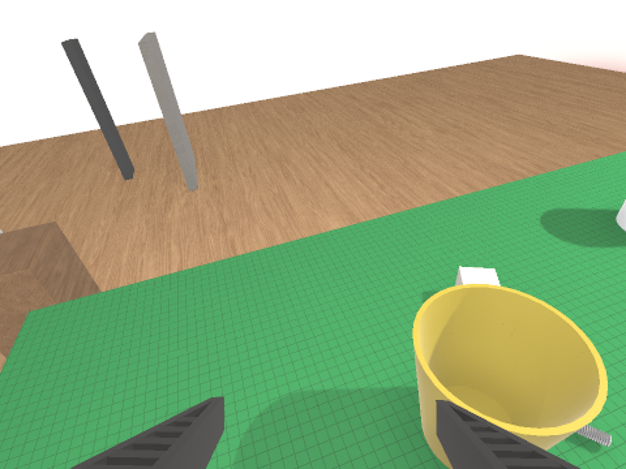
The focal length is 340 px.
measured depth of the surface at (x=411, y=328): 30 cm
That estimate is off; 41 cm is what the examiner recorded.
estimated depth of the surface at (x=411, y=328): 41 cm
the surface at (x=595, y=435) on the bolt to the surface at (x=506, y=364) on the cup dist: 9 cm
